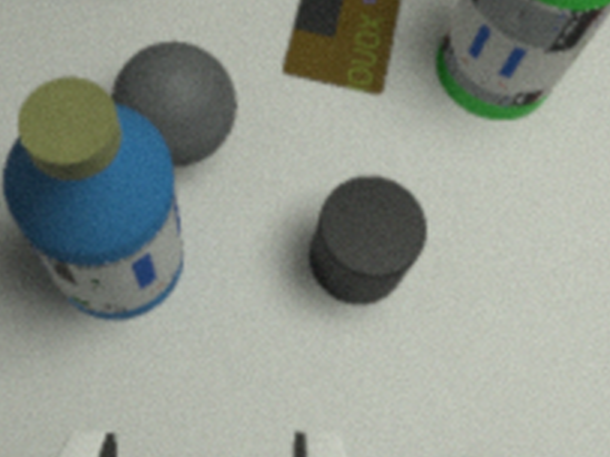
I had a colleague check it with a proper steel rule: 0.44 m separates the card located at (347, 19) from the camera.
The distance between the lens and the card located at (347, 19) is 0.44 m.
